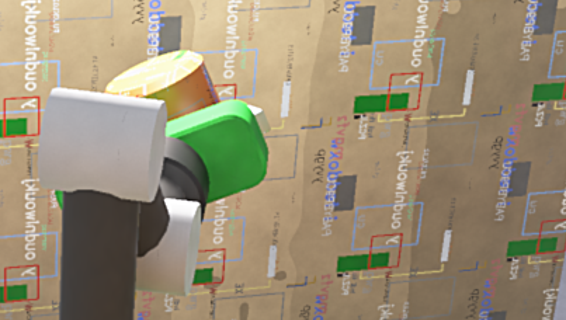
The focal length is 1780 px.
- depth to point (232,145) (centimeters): 127.6
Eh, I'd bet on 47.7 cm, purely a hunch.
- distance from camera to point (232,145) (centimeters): 127.6
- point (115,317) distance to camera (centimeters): 111.6
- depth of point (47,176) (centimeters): 106.4
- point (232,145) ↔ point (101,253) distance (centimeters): 21.1
